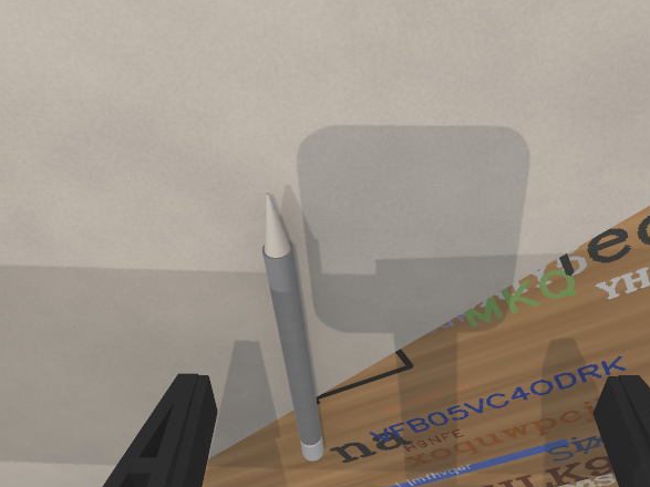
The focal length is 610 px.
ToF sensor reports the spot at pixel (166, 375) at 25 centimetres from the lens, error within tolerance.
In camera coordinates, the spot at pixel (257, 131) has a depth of 17.2 centimetres.
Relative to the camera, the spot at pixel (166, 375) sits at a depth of 25 centimetres.
